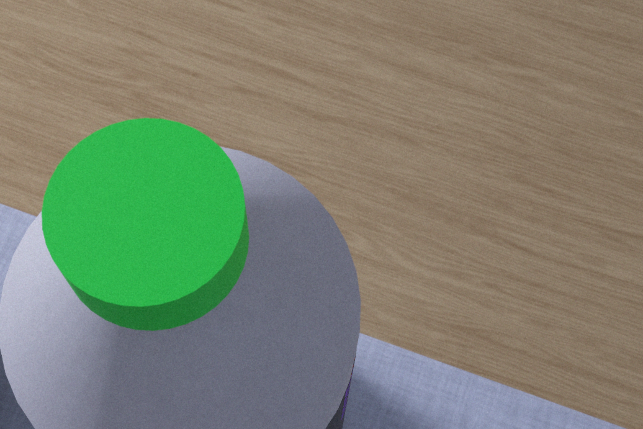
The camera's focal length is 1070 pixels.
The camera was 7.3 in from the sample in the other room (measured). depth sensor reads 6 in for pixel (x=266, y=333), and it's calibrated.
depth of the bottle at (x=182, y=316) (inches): 5.3
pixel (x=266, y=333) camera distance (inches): 6
